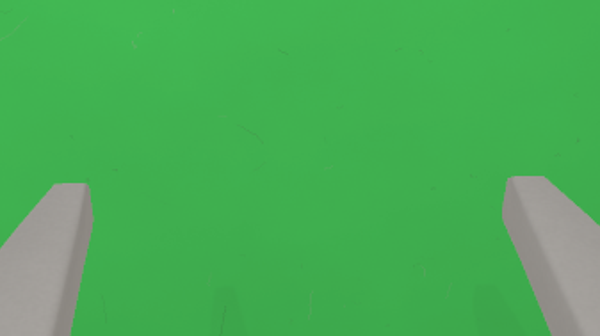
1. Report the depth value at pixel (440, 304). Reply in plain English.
Roughly 31.9 centimeters from the viewpoint.
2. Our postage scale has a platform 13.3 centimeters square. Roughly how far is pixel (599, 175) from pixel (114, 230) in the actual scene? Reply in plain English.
roughly 15.5 centimeters
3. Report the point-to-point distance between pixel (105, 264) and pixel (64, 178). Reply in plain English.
I get 3.6 centimeters.
